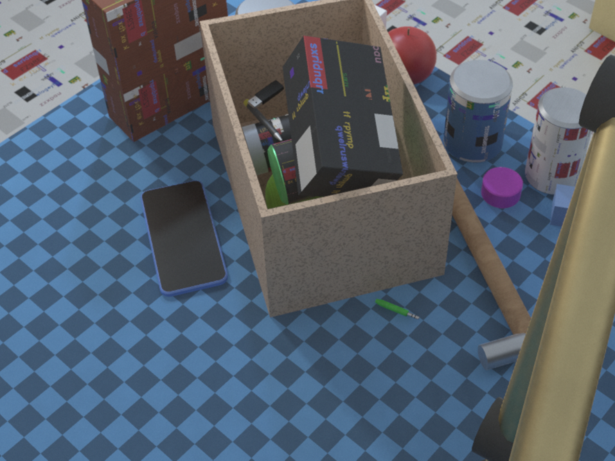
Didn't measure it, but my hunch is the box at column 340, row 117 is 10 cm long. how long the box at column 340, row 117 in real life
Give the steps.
Distance from the camera ≈ 105.8 cm
Edges: (332, 40), (351, 190)
Size in pixels = √((351 - 332)² + (190 - 40)²) = 151 px
Focal length ≈ 1030 px
Real size = distance from the camera · size in pixels / focal length = 105.8 · 151 / 1030 = 15.5 cm
